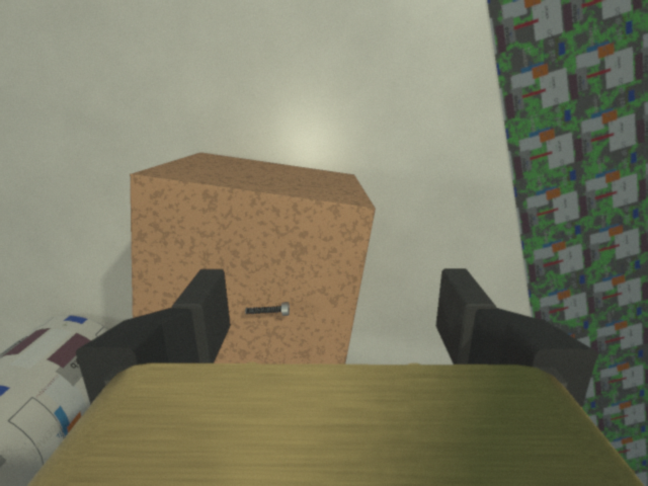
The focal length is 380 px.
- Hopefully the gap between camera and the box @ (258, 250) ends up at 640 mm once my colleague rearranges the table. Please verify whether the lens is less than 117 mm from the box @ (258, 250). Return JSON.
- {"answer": false}
